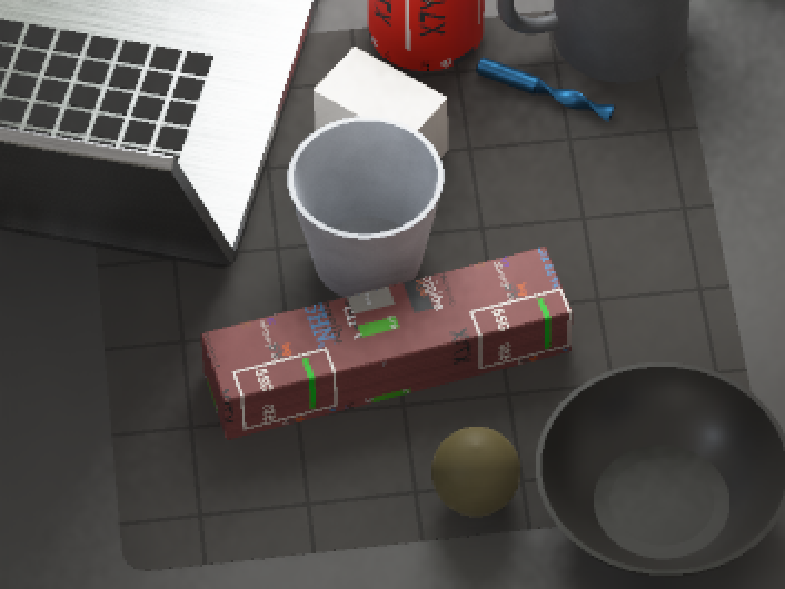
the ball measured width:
0.05 m
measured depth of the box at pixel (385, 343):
2.35 m
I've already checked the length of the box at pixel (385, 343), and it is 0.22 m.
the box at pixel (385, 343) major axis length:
0.22 m
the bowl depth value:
2.57 m
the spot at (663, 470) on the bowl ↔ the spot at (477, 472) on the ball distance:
0.12 m
